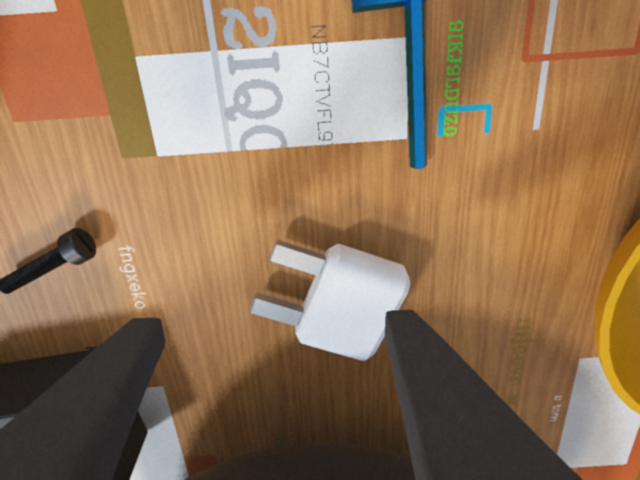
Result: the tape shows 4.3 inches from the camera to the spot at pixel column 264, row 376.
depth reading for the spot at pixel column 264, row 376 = 4.3 inches.
